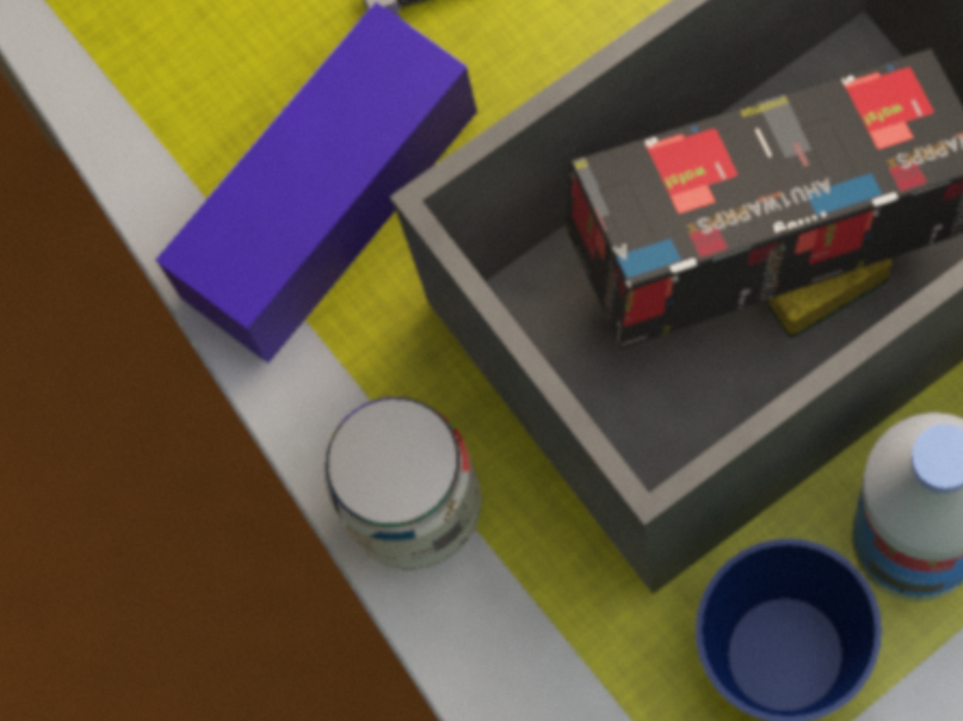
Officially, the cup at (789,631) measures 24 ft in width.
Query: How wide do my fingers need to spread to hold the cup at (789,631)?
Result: It looks closer to 0.3 ft, so I'd double-check that 24 ft.
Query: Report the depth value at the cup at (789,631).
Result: approx. 4.5 ft
